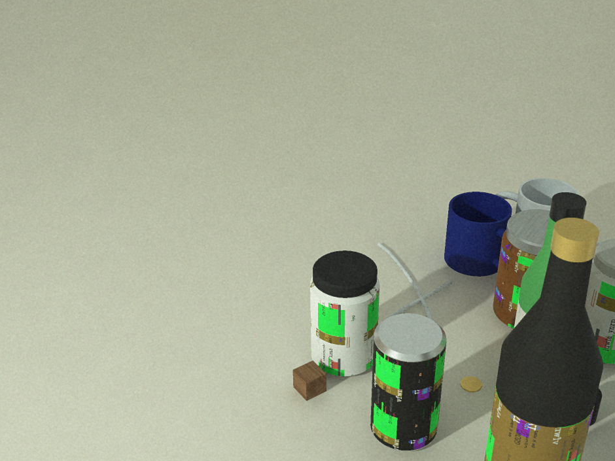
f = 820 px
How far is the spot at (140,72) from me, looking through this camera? 159 cm from the camera.
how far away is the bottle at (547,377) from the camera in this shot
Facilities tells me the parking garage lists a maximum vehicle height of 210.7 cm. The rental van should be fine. The camera is 58.1 cm from the bottle at (547,377).
